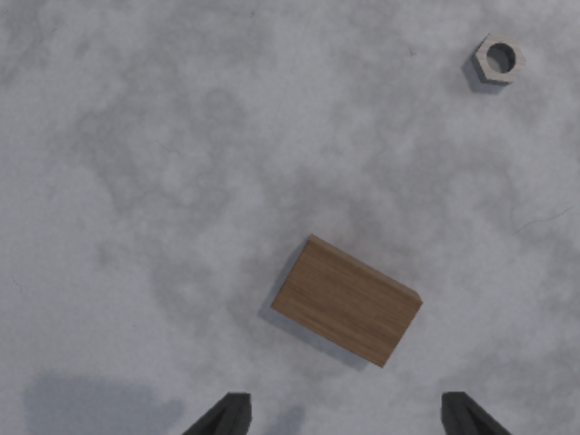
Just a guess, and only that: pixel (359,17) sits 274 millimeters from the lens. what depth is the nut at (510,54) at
about 195 millimeters

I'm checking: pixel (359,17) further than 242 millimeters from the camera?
nope

